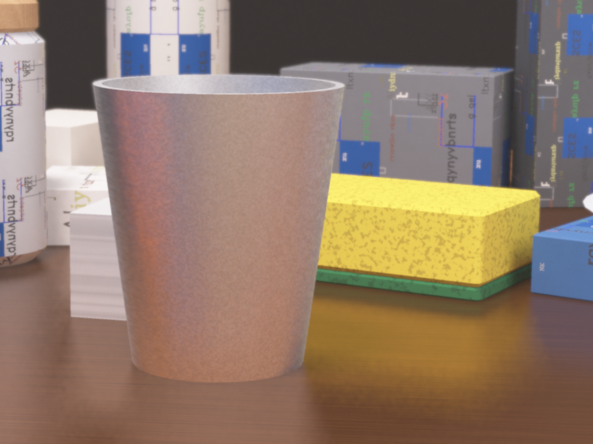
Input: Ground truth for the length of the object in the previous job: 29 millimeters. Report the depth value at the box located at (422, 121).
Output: Around 887 millimeters
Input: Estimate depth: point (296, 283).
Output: Around 515 millimeters
